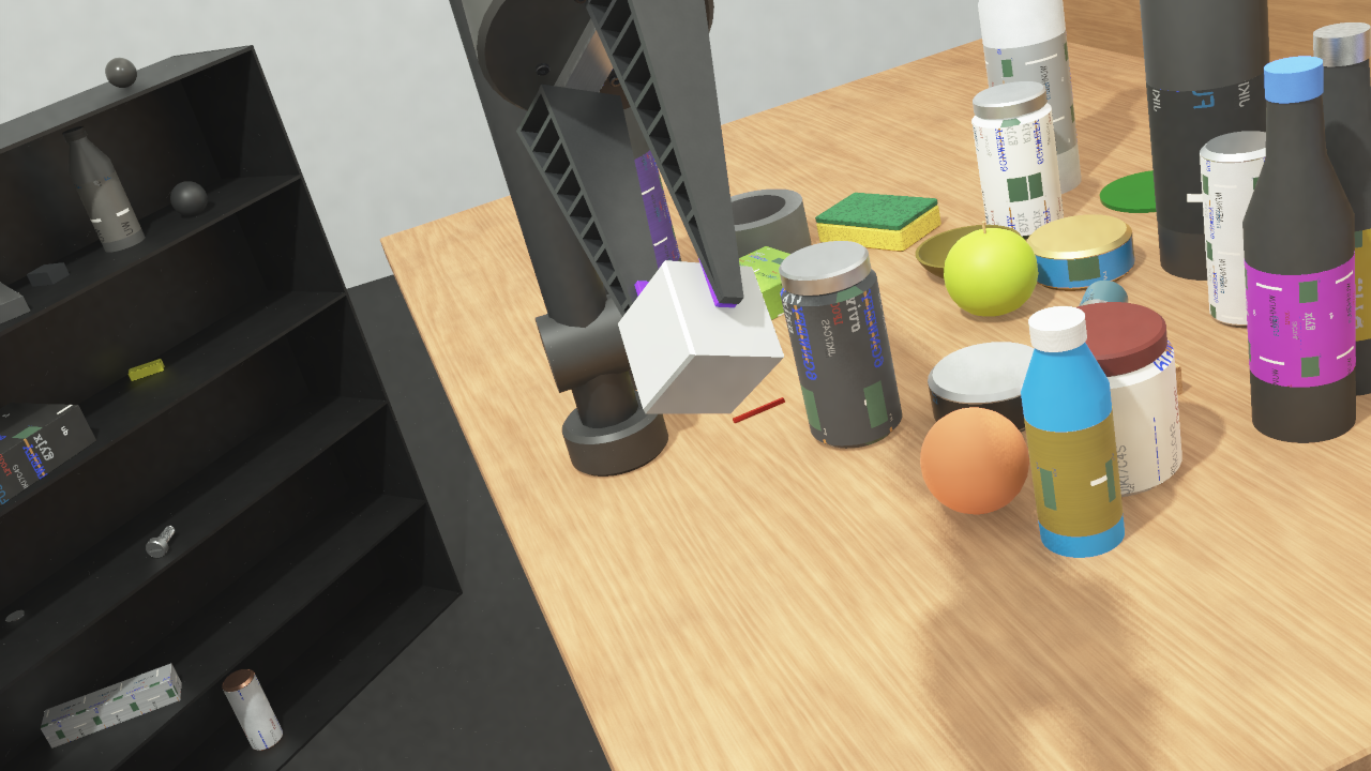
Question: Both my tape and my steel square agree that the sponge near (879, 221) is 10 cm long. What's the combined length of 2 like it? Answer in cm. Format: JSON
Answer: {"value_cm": 20}

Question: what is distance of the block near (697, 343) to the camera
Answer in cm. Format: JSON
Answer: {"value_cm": 31.2}

